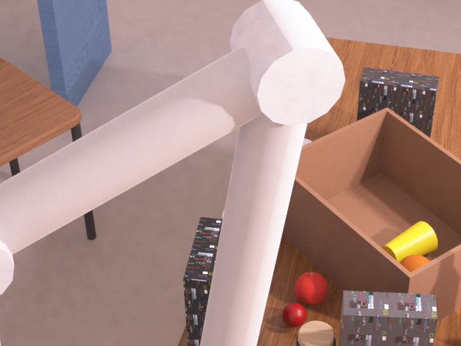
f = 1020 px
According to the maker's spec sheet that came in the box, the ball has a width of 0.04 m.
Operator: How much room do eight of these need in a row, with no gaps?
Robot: 0.32 m
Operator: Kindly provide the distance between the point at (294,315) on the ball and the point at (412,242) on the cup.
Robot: 0.27 m
